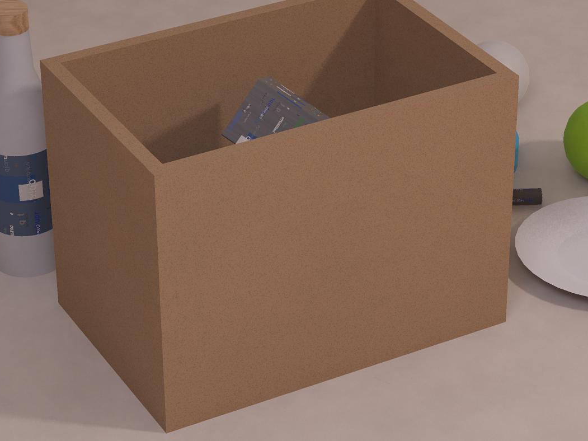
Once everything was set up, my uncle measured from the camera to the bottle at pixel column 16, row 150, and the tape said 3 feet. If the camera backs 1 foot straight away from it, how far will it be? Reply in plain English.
It works out to 4 feet.
